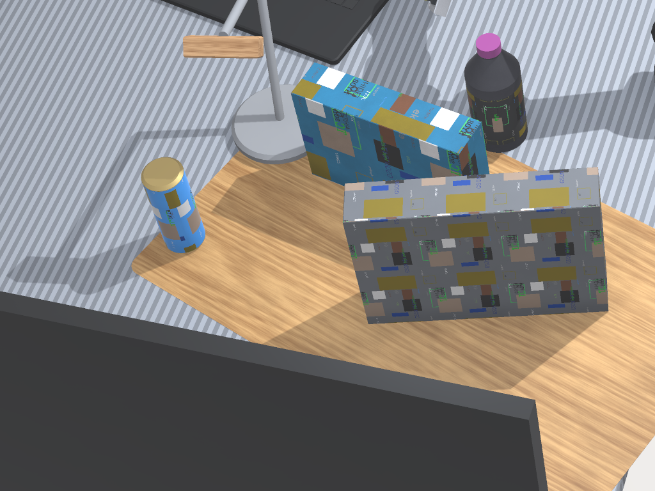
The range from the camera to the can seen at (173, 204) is 2.37 m.
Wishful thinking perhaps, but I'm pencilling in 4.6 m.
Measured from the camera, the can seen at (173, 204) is 2.37 m away.
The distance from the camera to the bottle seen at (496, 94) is 2.38 m.
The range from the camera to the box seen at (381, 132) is 2.33 m.
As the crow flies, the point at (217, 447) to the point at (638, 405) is 0.59 m.
